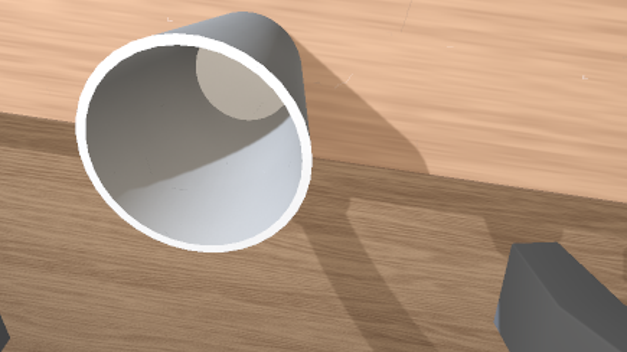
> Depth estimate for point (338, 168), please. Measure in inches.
46.5in
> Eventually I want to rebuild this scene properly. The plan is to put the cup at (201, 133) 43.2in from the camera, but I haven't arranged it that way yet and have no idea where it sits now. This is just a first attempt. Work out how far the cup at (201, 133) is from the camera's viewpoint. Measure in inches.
8.5in
